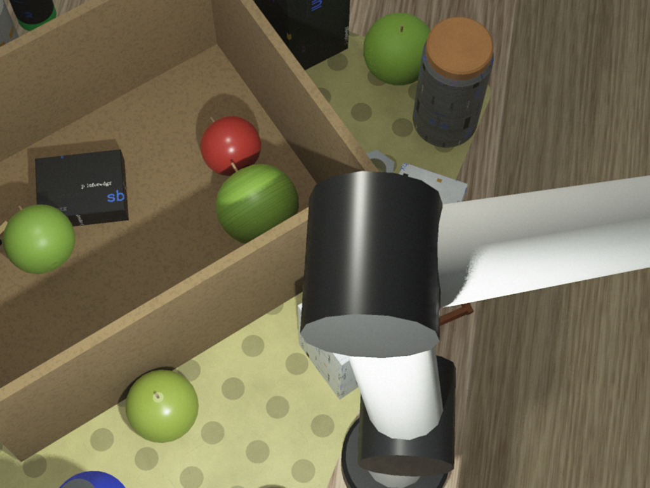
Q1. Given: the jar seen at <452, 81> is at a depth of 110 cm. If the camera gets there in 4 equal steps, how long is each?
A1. 27.5 cm

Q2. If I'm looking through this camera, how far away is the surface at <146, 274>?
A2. 116.2 cm

